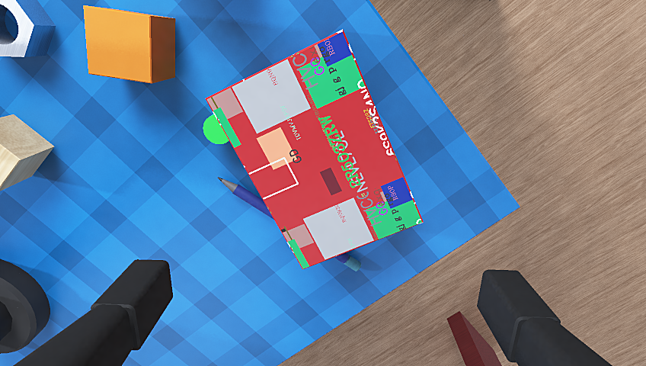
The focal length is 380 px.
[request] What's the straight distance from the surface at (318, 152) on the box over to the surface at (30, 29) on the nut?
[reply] Around 201 millimeters.
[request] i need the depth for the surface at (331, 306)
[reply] I'd say 333 millimeters.
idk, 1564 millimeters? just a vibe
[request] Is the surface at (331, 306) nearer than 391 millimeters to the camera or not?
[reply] Yes.
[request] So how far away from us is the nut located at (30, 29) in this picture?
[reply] Looks like 237 millimeters.
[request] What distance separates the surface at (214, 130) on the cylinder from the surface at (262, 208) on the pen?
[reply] It comes to 72 millimeters.
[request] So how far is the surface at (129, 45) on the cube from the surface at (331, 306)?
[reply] It comes to 251 millimeters.
